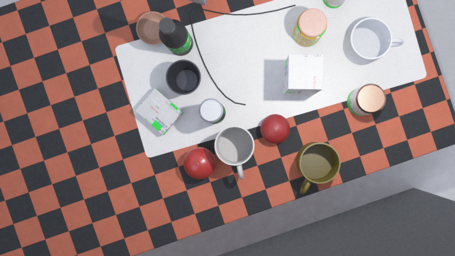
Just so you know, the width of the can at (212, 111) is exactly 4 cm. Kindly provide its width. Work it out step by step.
Physical size: about 4.0 cm (as stated)
Answer: 4.0 cm
